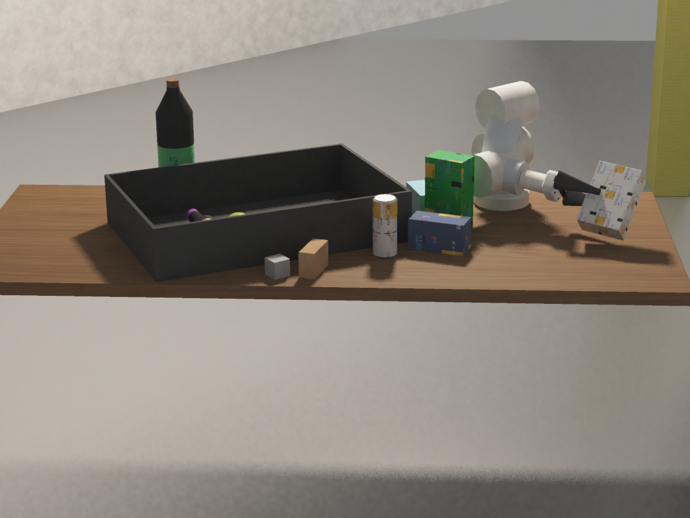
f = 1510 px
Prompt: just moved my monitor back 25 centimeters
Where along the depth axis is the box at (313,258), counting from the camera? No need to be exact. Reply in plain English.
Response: It's roughly 320 centimeters from the lens.

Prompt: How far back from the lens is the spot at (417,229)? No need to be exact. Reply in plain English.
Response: I'd say 336 centimeters.

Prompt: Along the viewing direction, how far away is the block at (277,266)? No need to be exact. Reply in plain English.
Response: About 321 centimeters from the camera.

